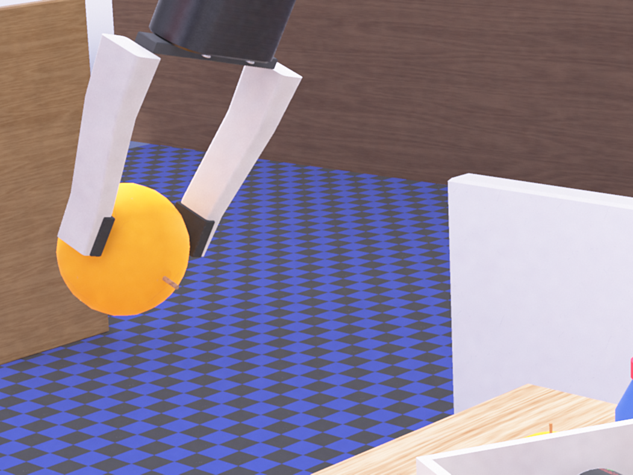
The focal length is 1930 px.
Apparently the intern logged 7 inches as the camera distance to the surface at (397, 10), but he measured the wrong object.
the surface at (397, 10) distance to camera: 229.5 inches
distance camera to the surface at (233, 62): 38.5 inches
